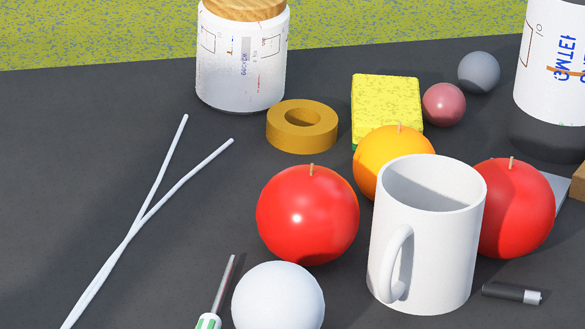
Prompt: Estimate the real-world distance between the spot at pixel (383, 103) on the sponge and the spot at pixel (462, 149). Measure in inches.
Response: ~3.2 inches

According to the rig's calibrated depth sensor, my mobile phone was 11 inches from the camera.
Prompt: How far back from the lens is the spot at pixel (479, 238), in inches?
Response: Its depth is about 46.6 inches.

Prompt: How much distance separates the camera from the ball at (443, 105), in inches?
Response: The ball at (443, 105) sits about 53.4 inches away.

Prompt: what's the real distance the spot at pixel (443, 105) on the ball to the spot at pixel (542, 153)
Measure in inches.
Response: Close to 3.8 inches.

